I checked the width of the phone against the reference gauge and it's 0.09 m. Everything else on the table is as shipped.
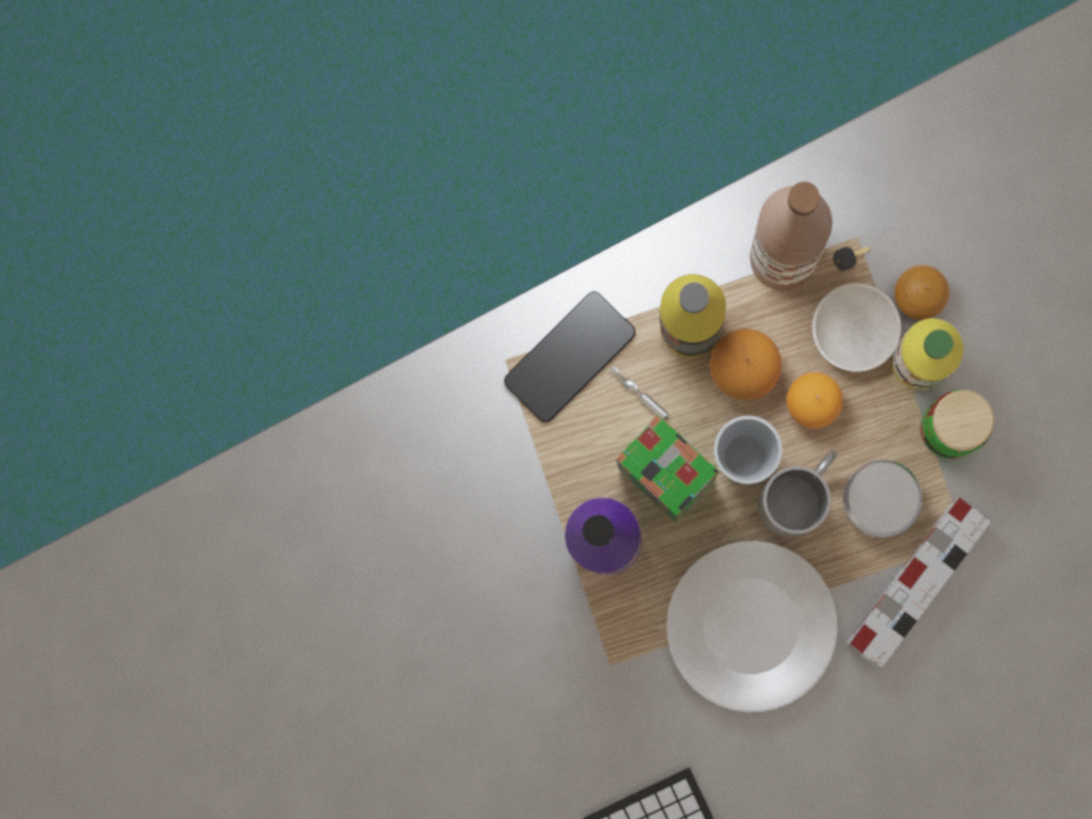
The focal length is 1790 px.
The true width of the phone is 0.09 m.
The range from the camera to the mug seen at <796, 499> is 2.49 m.
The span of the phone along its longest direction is 0.18 m.
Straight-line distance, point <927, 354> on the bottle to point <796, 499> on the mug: 0.29 m.
